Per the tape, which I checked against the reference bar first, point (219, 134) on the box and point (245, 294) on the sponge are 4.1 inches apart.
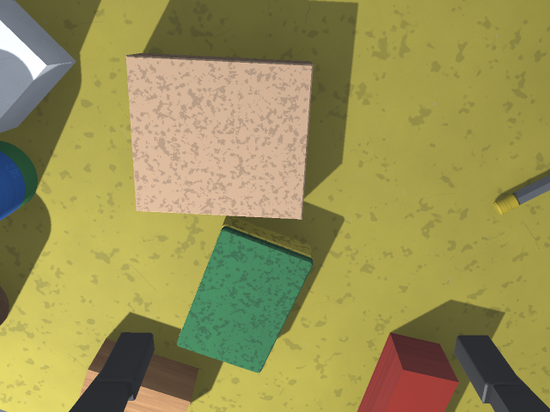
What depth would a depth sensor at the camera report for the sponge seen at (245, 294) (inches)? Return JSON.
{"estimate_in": 11.3}
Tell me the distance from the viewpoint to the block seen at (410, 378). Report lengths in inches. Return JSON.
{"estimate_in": 11.5}
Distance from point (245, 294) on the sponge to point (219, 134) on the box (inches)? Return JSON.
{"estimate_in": 4.1}
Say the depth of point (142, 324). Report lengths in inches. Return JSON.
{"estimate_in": 12.9}
